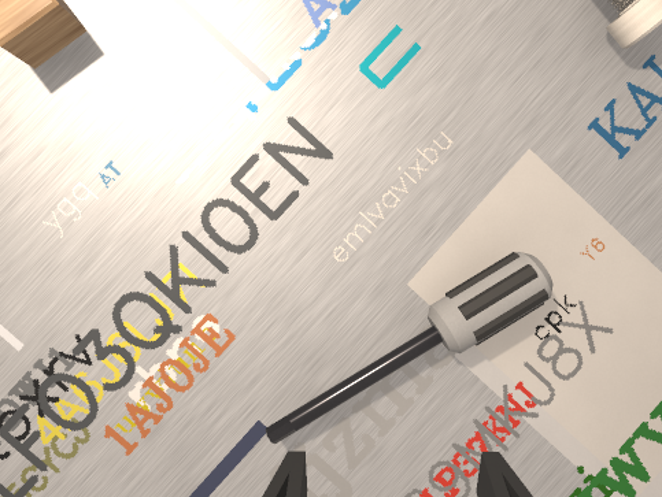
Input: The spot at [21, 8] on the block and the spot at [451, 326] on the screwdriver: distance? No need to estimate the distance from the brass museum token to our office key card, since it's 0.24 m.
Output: Approximately 0.185 m.
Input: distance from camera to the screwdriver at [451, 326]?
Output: Approximately 0.193 m.
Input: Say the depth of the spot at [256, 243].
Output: Approximately 0.213 m.
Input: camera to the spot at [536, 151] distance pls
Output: Approximately 0.216 m.
